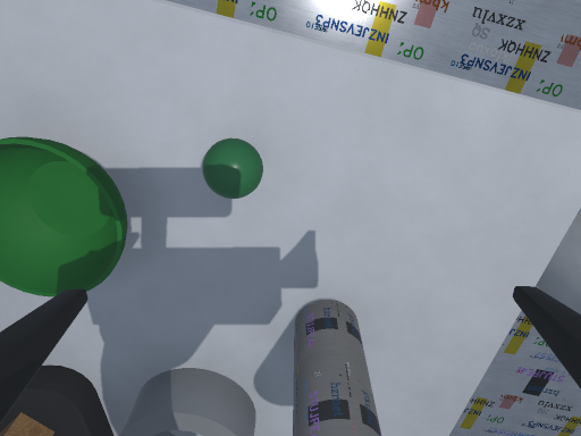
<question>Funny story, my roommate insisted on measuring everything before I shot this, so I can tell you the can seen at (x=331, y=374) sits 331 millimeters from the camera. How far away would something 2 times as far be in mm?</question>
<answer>662 millimetres</answer>
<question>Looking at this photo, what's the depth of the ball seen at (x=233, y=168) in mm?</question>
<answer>323 millimetres</answer>
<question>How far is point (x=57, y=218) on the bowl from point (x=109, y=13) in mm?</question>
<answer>196 millimetres</answer>
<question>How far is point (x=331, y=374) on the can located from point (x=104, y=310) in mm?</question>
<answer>263 millimetres</answer>
